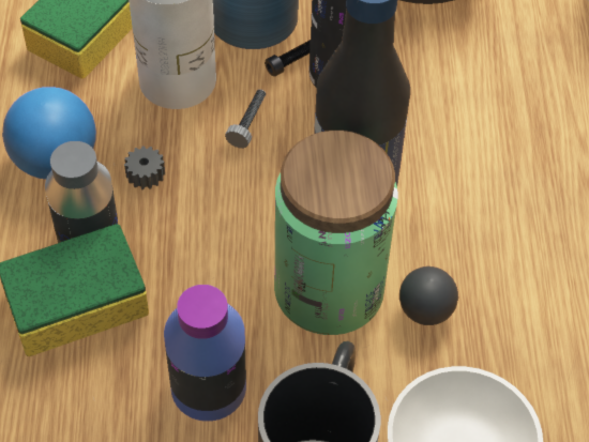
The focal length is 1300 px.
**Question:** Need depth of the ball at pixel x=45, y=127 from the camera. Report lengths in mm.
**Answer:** 900

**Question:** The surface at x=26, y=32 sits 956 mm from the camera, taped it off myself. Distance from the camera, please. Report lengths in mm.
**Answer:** 956

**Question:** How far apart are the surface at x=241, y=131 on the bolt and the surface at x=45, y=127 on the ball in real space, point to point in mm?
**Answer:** 139

